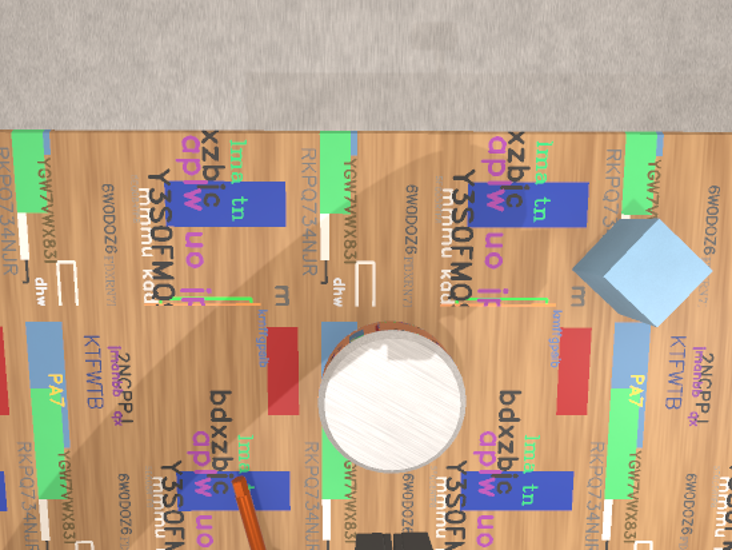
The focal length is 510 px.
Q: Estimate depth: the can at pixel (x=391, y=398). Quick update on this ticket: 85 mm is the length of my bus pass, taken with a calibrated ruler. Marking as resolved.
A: 288 mm
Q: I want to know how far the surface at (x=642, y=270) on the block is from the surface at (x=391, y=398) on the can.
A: 152 mm
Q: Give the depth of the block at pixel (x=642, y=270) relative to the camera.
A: 275 mm
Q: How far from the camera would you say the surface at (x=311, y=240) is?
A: 313 mm
